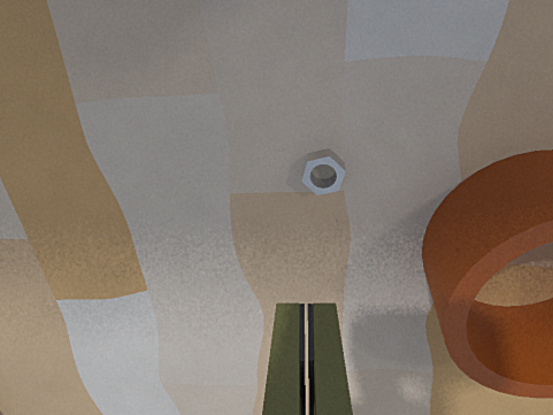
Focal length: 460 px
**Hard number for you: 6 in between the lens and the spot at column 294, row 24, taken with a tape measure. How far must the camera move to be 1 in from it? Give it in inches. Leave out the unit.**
5

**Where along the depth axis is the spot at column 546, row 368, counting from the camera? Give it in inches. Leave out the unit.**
7

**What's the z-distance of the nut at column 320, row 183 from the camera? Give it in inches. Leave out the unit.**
7

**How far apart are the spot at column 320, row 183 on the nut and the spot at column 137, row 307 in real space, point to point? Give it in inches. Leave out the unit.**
4

